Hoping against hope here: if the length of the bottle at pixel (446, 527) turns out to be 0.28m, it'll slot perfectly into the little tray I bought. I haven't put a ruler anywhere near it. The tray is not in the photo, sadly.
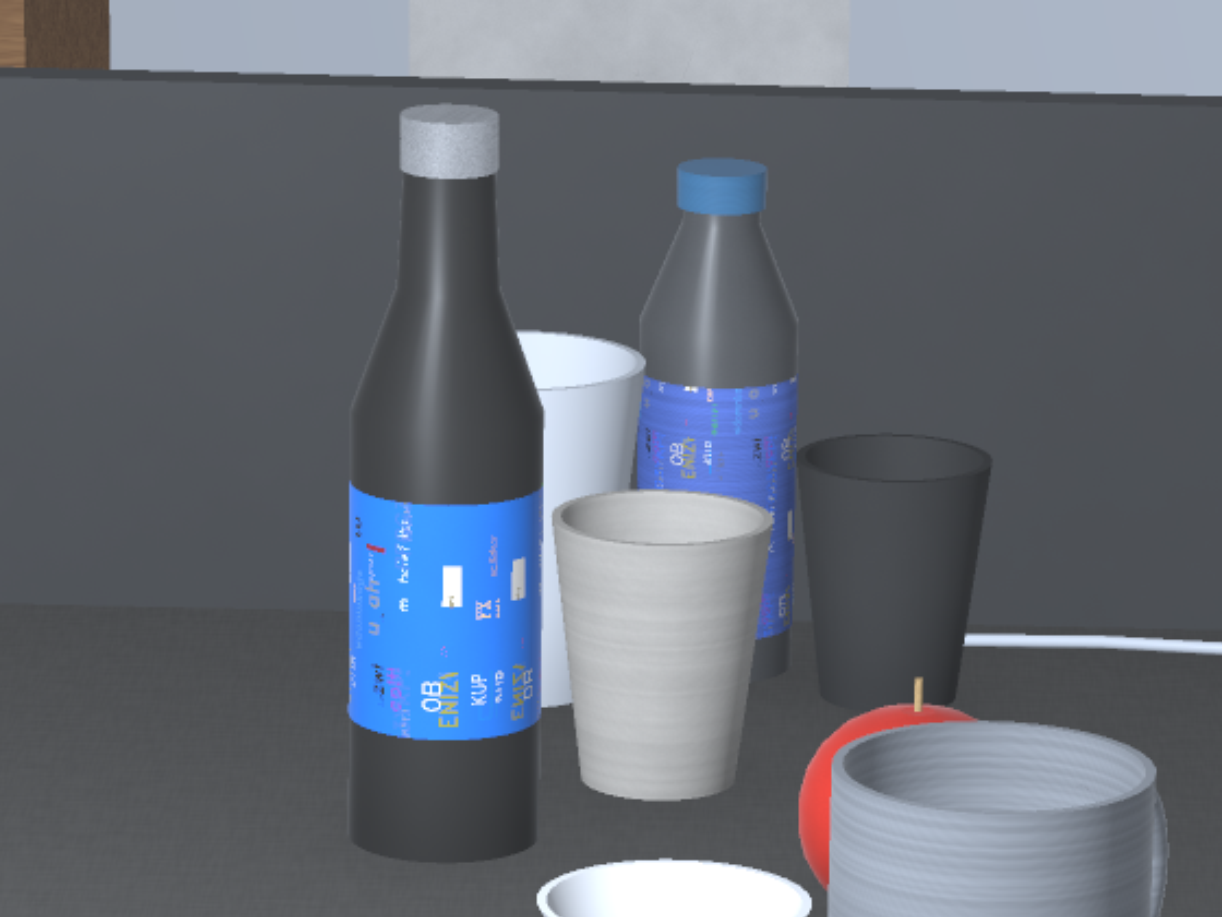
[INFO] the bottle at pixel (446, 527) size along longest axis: 0.24m
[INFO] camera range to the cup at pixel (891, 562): 2.43m
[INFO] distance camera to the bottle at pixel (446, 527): 2.24m
